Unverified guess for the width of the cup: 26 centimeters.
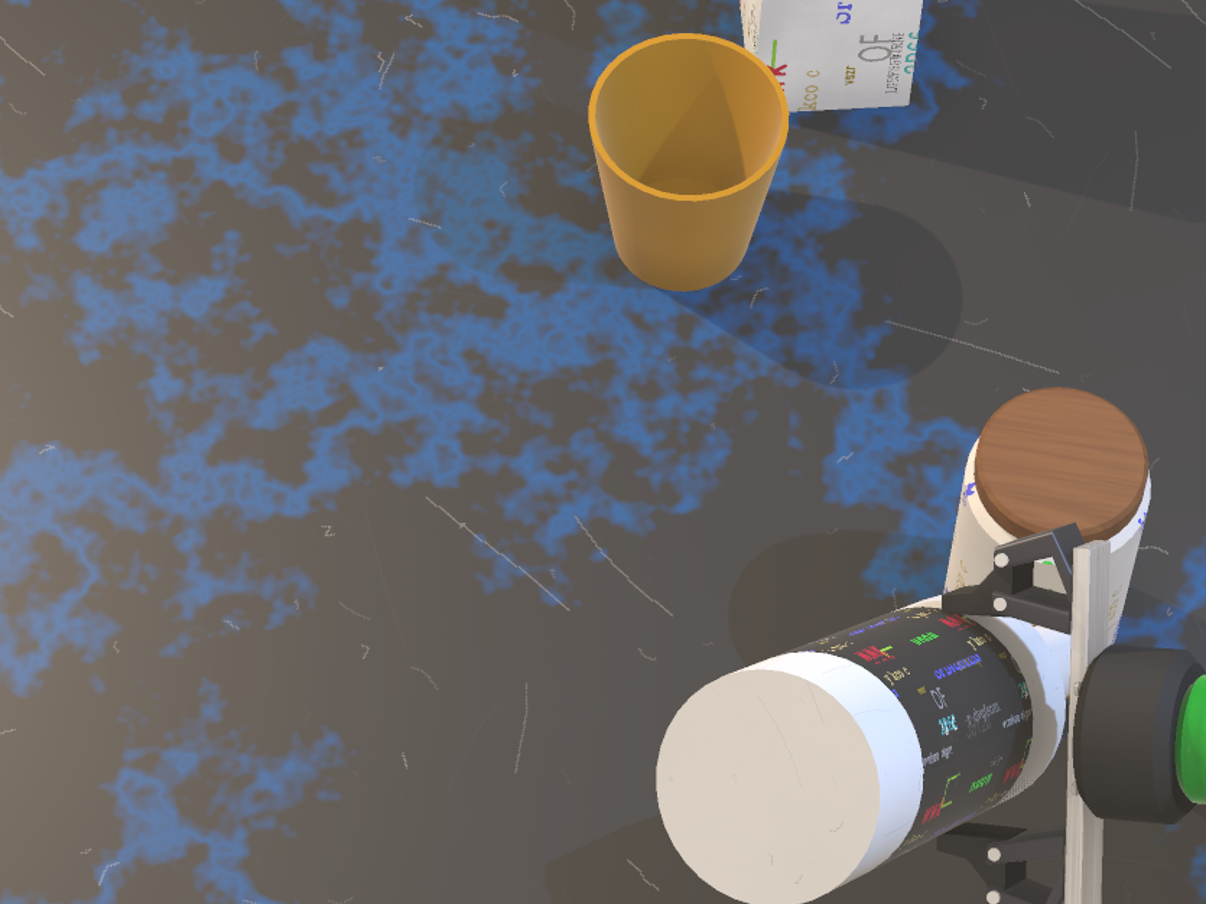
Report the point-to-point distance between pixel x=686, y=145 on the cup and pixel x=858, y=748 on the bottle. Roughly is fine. 70 centimeters
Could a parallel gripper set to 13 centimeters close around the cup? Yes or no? Yes
